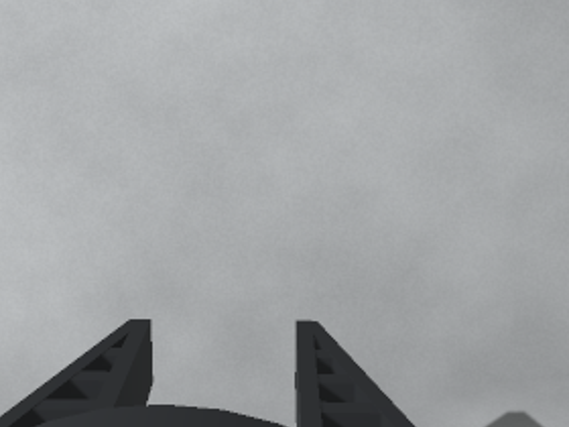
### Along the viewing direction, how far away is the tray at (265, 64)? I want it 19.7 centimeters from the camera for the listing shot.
18.8 centimeters

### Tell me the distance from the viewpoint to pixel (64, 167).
19.6 centimeters

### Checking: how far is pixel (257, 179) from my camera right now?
19.7 centimeters

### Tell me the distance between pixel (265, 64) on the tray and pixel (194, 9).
2.1 centimeters

